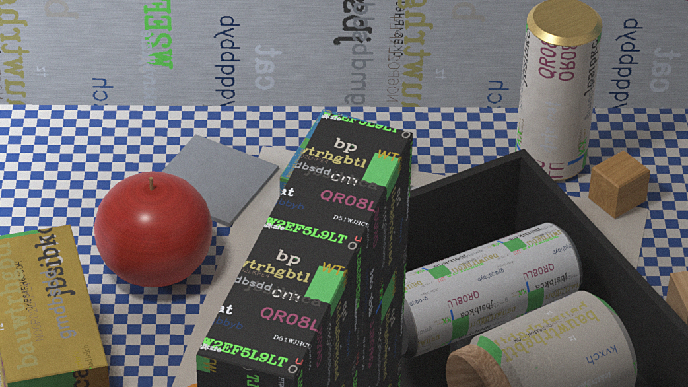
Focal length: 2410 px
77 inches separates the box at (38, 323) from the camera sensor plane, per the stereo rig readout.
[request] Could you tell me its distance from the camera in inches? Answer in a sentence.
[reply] That's given as 77 inches.
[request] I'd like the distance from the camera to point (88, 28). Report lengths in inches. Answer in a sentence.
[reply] The depth is 102.7 inches.
